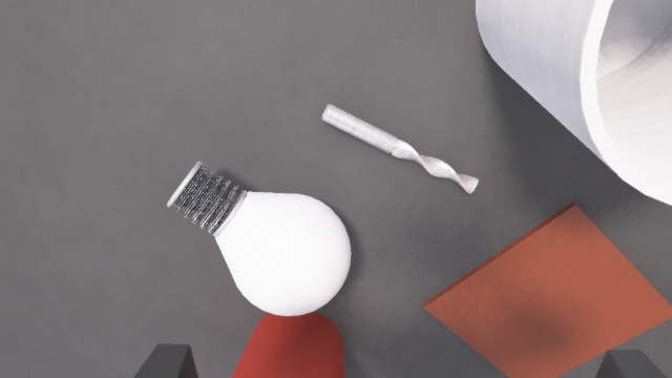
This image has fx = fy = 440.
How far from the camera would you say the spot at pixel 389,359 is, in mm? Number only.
284
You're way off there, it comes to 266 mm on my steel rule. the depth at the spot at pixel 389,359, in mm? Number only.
266
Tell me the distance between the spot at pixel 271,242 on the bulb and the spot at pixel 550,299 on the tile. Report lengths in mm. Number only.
154
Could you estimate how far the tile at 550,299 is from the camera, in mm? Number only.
232
